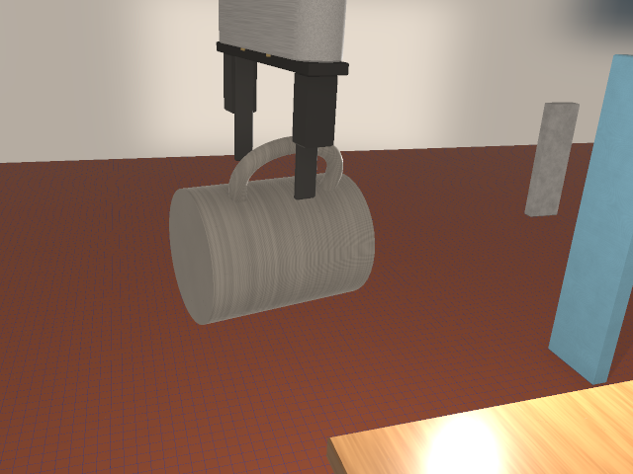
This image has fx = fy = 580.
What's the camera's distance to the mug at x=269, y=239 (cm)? 32.3 cm from the camera.
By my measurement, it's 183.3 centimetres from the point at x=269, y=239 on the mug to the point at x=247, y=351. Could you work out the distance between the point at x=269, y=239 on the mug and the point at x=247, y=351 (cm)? I get 183.3 cm.
